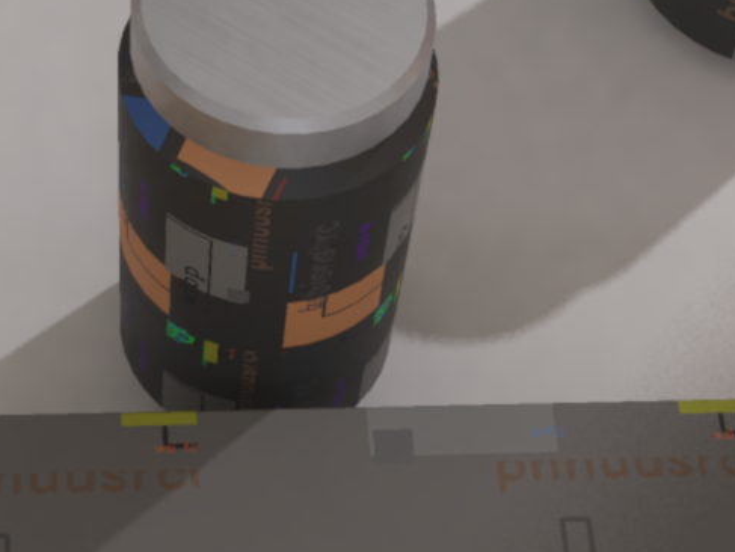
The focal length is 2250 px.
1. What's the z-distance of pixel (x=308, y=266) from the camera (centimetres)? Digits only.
45.5
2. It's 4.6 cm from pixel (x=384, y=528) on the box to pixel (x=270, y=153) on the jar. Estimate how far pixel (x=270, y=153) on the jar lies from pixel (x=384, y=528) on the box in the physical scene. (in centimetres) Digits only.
4.6
